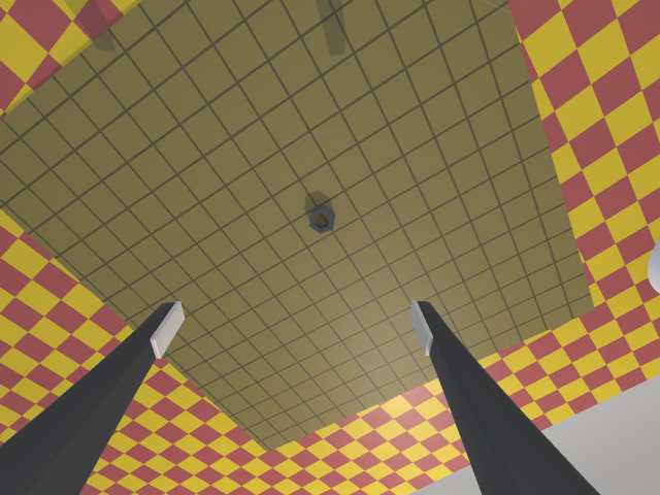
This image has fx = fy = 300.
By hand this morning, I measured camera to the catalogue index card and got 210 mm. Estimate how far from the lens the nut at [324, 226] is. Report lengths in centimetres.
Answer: About 20.8cm
